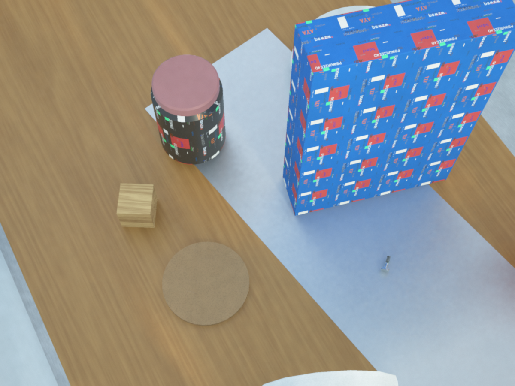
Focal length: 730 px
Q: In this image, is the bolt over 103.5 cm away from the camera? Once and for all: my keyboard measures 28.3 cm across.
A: Nope.
